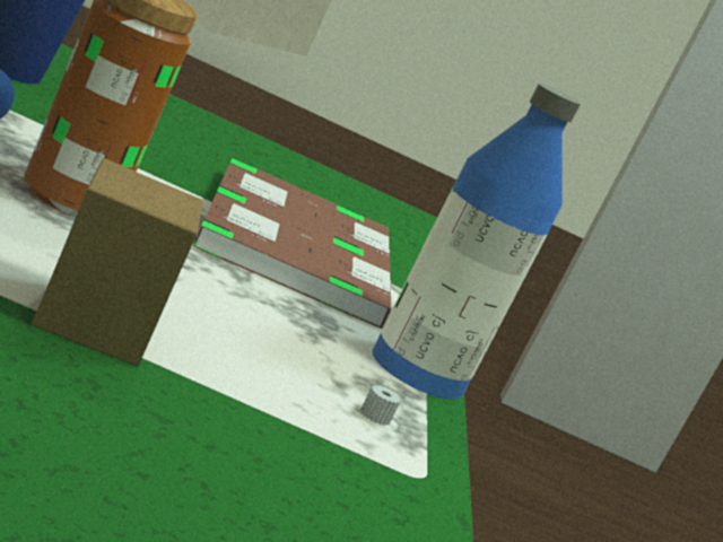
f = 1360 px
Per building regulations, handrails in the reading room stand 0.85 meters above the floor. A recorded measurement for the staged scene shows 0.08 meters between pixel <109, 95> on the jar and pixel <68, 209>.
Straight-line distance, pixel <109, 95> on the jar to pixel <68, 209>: 0.08 meters.
